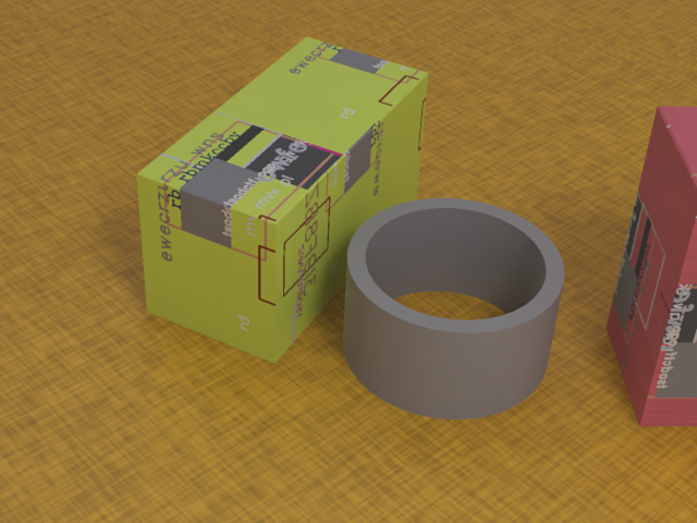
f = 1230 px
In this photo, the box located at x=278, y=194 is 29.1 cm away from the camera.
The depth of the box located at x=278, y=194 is 29.1 cm.
